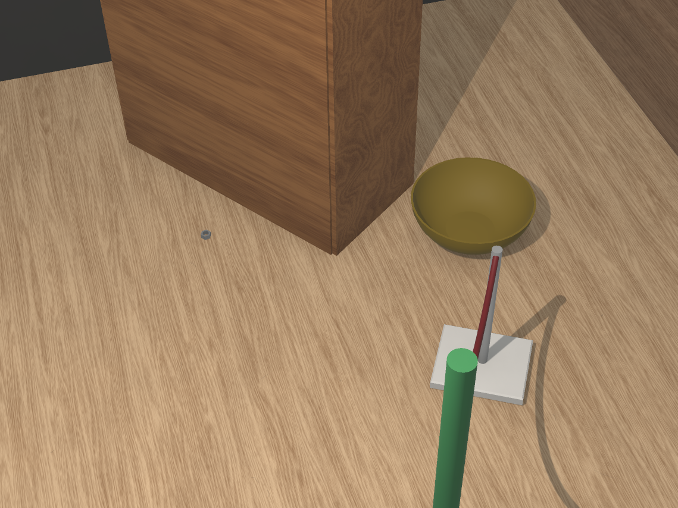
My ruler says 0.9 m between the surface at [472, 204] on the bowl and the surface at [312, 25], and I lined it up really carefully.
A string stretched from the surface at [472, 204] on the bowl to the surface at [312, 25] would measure 0.9 m.
